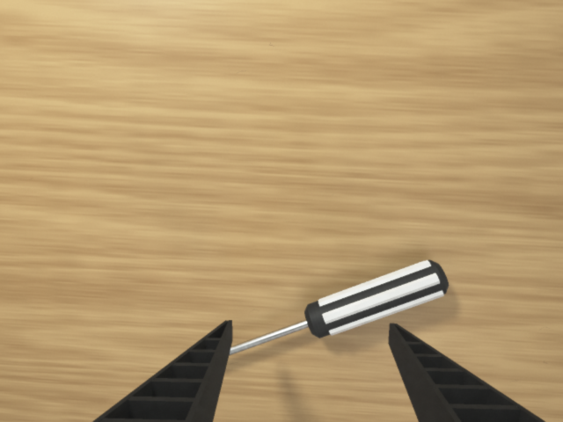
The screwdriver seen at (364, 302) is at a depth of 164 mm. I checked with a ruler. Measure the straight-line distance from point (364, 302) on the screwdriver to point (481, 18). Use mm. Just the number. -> 132
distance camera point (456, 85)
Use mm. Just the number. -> 161
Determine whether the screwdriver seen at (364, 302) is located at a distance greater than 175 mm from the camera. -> no
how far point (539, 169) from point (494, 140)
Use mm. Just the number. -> 25
